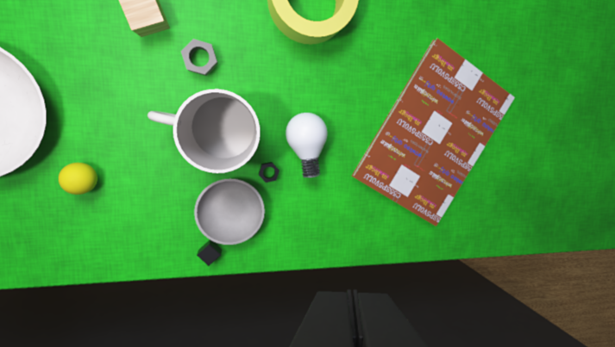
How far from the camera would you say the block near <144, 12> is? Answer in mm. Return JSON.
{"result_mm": 405}

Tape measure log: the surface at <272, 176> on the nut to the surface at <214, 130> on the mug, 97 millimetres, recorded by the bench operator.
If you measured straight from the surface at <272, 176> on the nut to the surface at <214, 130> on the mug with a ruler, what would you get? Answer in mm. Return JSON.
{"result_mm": 97}

